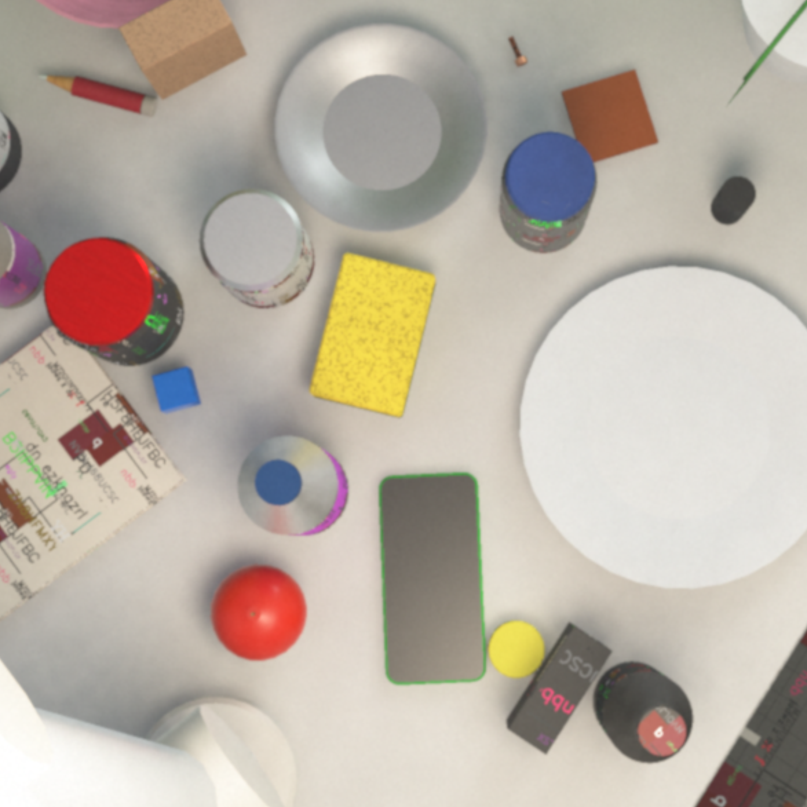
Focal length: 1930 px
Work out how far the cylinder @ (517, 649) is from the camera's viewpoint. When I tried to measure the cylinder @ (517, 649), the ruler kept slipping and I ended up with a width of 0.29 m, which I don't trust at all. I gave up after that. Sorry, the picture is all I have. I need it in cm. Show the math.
Real span ~ 4.1 cm
Endpoints: (491, 661), (540, 637)
Span in the image = sqrt((540 - 491)**2 + (661 - 637)**2) = 55 px
Depth = focal length * real span / span in the image = 1930 * 4.1 / 55 = 143.9 cm
